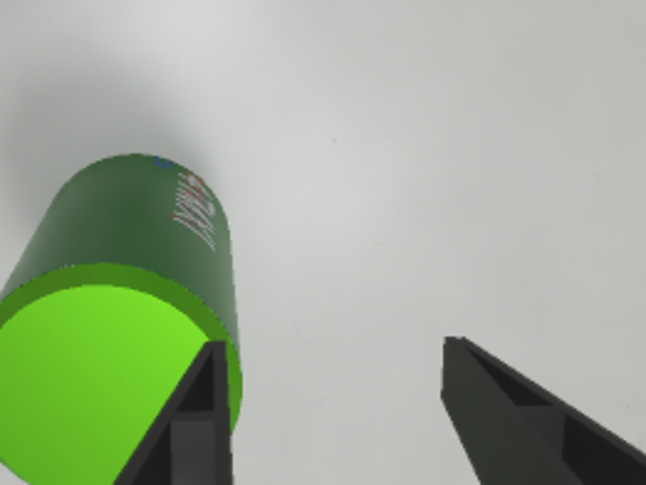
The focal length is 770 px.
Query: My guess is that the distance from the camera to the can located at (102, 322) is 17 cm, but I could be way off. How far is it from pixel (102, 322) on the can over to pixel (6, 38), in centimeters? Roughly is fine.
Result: approximately 13 cm
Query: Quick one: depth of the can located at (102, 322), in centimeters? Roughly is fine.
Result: approximately 19 cm
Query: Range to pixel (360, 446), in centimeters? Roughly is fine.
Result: approximately 36 cm
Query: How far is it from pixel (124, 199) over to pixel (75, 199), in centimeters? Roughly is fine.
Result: approximately 2 cm
